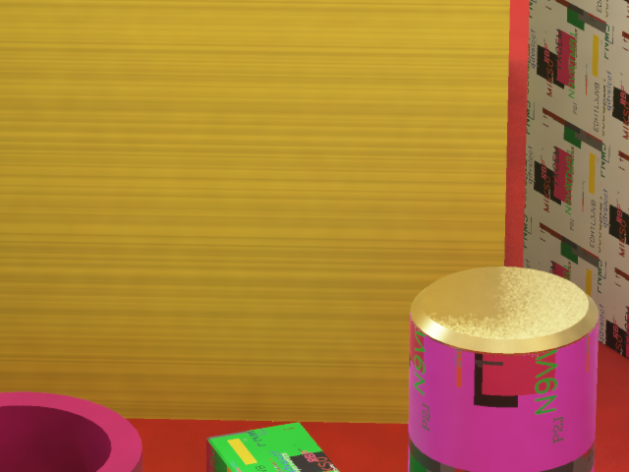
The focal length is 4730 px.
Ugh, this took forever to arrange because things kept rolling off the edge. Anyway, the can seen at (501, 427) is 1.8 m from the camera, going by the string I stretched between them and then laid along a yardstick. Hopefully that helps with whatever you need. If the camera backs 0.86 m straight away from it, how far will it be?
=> It works out to 2.66 m.
